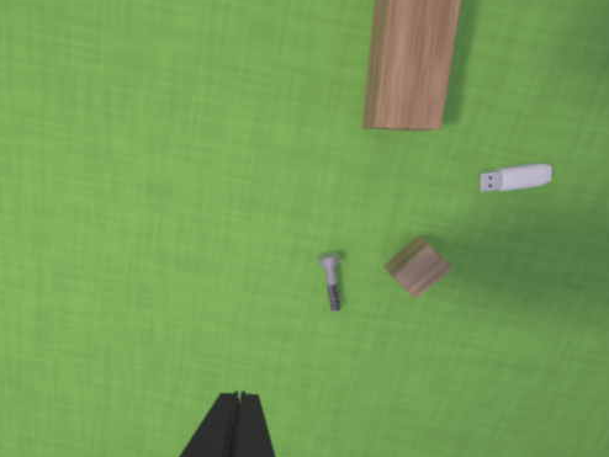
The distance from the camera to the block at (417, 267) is 0.236m.
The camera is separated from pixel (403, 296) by 0.266m.
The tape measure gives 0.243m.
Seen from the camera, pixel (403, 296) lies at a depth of 0.243m.
